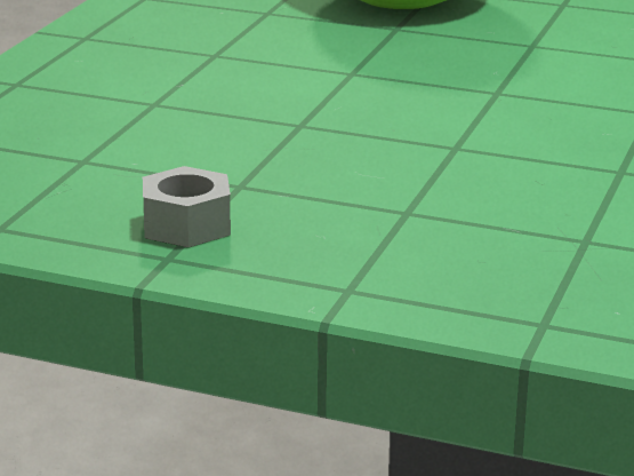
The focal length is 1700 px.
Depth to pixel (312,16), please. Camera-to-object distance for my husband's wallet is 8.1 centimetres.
Looks like 69.6 centimetres.

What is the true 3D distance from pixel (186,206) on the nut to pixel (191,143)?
They're about 8.1 centimetres apart.

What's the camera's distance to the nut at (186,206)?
49.5 centimetres or so.

